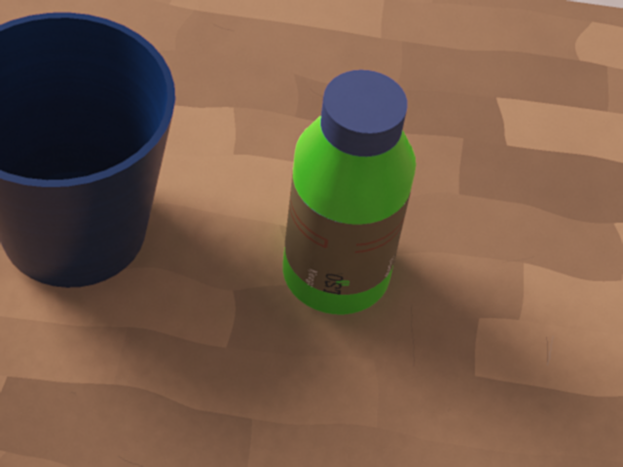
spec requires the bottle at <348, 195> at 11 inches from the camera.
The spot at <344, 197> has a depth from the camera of 18.1 inches.
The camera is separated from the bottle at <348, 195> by 18.1 inches.
